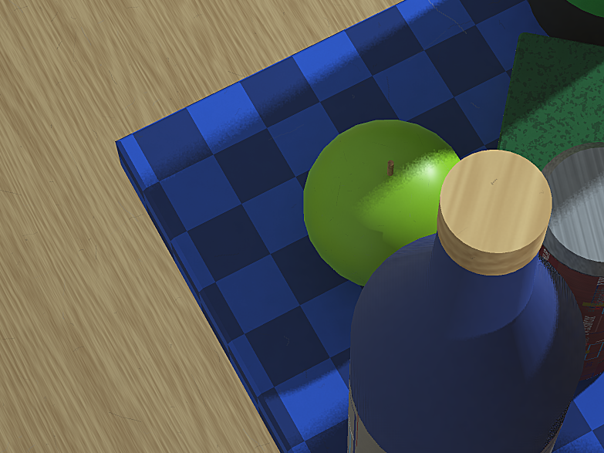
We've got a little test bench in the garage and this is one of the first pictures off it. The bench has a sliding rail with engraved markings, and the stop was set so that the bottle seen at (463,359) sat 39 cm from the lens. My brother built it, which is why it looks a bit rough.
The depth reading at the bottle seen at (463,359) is 39 cm.
